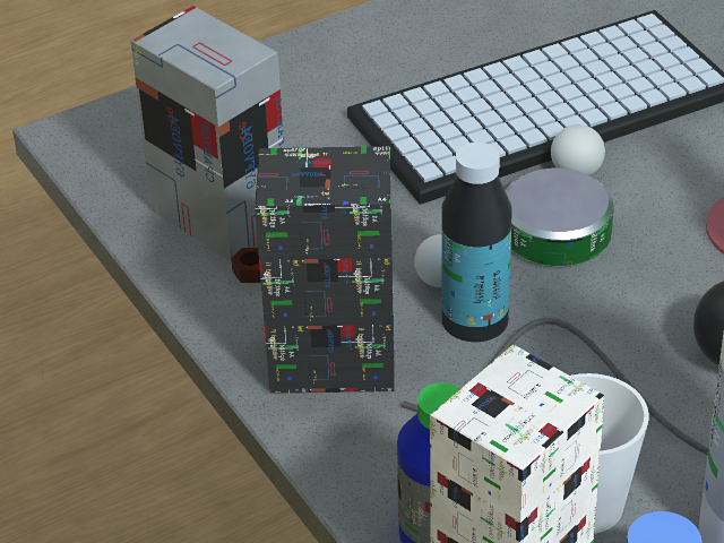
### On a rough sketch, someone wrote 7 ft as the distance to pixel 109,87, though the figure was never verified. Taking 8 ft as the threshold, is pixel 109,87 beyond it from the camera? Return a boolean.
true

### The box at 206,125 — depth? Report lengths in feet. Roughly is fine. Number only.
5

